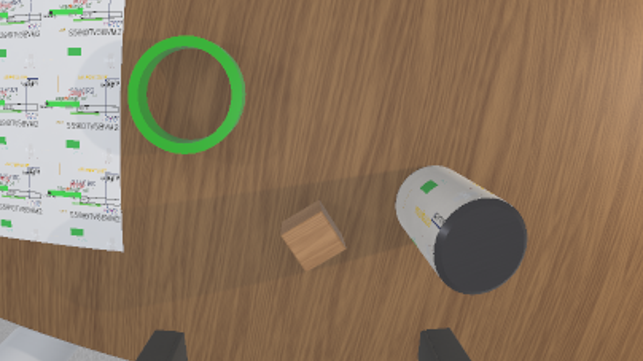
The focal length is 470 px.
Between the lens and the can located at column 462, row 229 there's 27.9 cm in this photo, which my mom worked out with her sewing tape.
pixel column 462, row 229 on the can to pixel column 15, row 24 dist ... 40.7 cm.
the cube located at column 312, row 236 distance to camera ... 36.3 cm.
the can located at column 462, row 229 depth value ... 27.9 cm.
